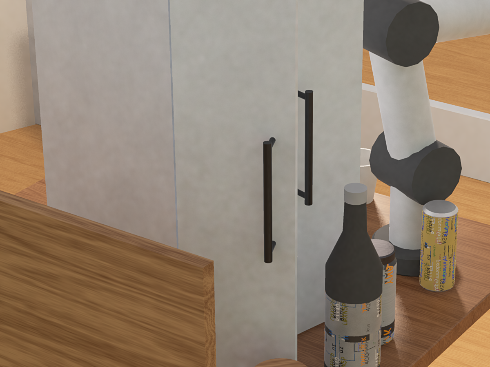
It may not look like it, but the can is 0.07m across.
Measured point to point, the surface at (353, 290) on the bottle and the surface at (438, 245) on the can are 0.44m apart.
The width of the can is 0.07m.
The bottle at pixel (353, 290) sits 2.8m from the camera.
